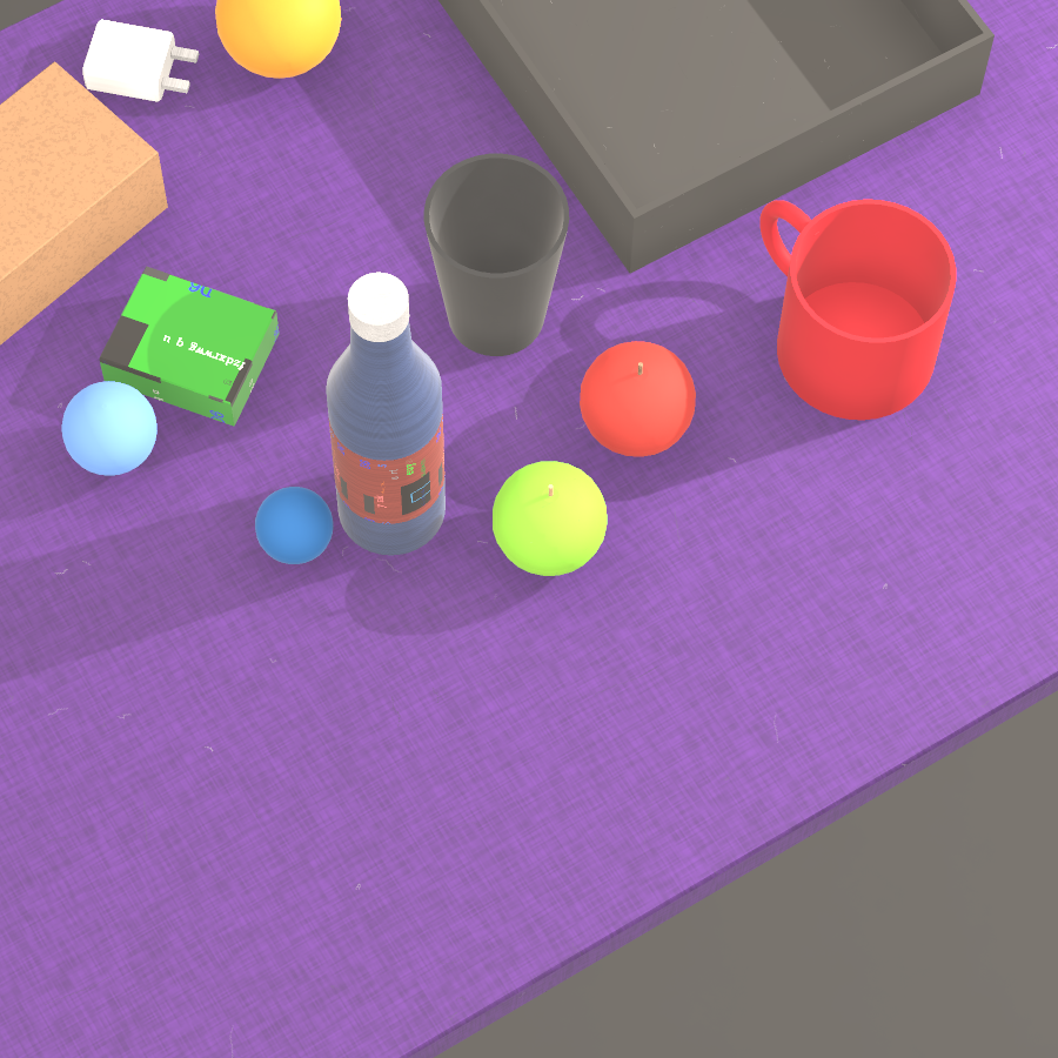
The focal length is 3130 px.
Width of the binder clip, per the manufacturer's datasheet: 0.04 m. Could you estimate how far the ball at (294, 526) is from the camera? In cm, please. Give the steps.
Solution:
Real span: about 4.1 cm
Endpoints: (255, 525), (332, 525)
Span in the image = 332 - 255 = 77 px
Depth = focal length * real span / span in the image = 3130 * 4.1 / 77 = 166.7 cm
